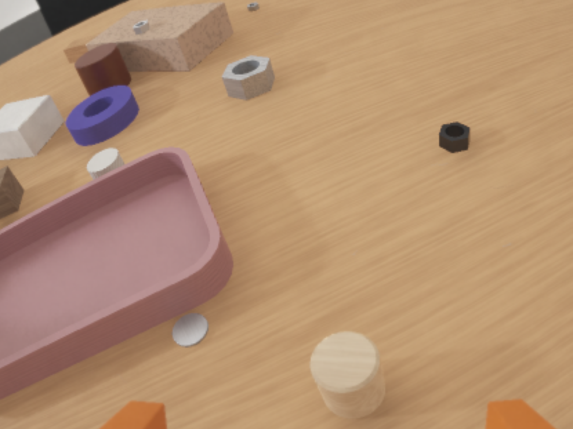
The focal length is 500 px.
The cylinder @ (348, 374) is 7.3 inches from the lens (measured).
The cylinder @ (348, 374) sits 7.3 inches from the camera.
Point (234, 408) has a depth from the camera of 8.6 inches.
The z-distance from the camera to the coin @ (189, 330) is 10 inches.
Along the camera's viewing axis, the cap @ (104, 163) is 14.2 inches out.
